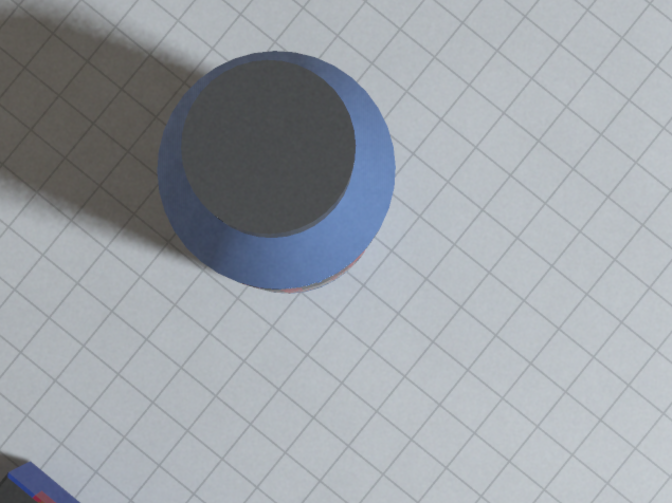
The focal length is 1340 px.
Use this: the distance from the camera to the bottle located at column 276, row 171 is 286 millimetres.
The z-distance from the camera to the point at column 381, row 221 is 331 millimetres.
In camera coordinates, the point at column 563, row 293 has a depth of 436 millimetres.
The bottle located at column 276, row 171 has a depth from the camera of 286 millimetres.
